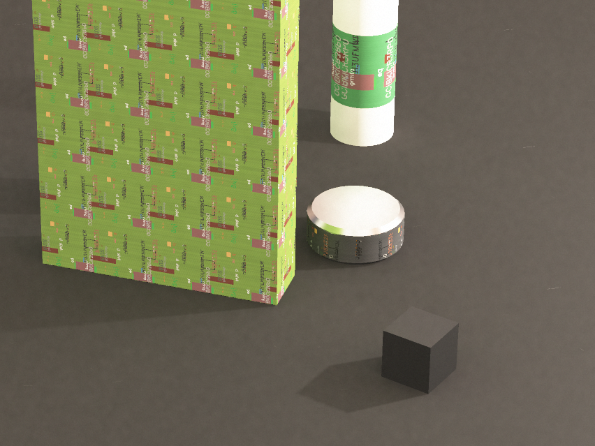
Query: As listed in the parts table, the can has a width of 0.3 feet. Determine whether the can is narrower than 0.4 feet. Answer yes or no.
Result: yes
